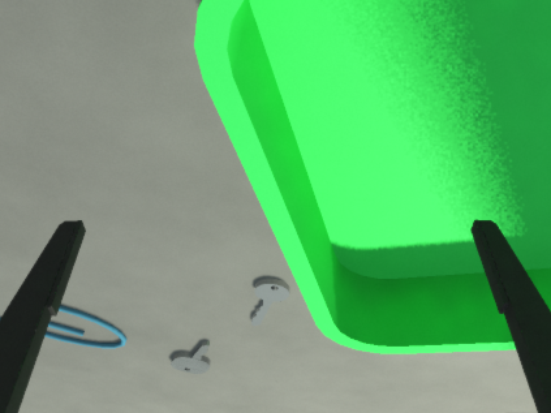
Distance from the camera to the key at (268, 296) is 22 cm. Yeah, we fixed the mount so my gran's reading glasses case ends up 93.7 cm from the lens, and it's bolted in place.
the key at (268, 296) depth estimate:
22 cm
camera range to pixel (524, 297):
9.3 cm
